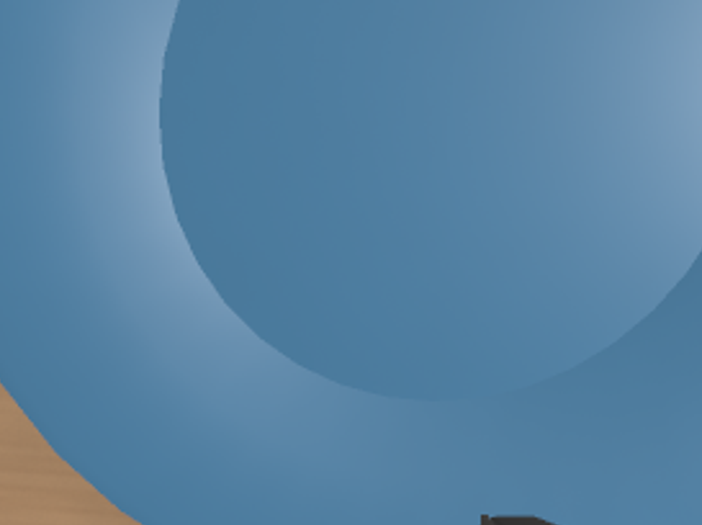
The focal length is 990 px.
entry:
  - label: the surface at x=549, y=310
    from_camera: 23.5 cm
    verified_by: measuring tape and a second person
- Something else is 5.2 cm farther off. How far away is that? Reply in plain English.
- Going by the figure you gave, it's 28.7 cm.
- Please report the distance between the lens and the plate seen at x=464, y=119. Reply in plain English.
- The z-distance from the camera to the plate seen at x=464, y=119 is 22.2 cm.
